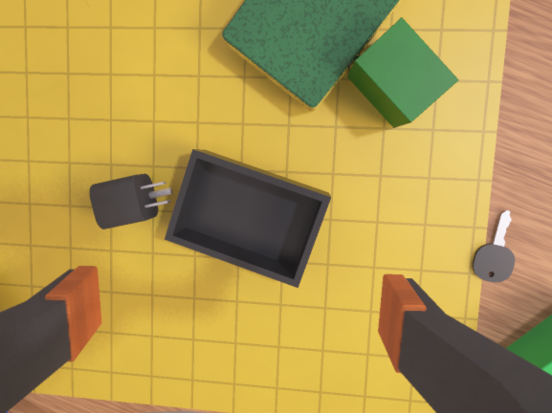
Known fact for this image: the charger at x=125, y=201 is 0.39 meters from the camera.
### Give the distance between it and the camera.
0.39 meters

